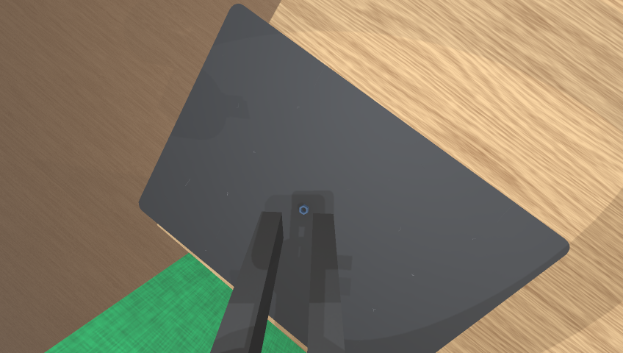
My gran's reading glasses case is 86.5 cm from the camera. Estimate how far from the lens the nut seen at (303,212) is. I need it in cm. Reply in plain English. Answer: The camera is separated from the nut seen at (303,212) by 33.4 cm.
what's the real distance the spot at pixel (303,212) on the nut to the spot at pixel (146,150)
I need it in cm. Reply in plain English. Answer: In the real scene, the spot at pixel (303,212) on the nut and the spot at pixel (146,150) are separated by 168.2 cm, point to point.
